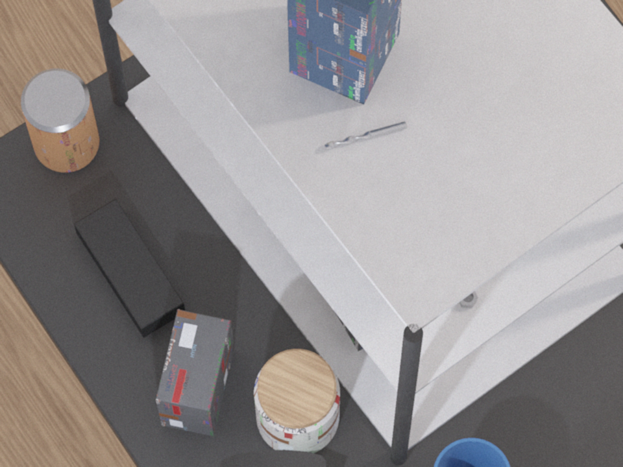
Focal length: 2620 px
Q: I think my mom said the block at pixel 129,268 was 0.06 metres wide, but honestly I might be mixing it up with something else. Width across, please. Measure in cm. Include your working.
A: Depth ≈ 254.9 cm
Edge pixels: (108, 281), (151, 253)
Apparent size = √((151 - 108)² + (281 - 253)²) = 51 px
Real size = depth × apparent size / focal length = 254.9 × 51 / 2620 = 5.0 cm
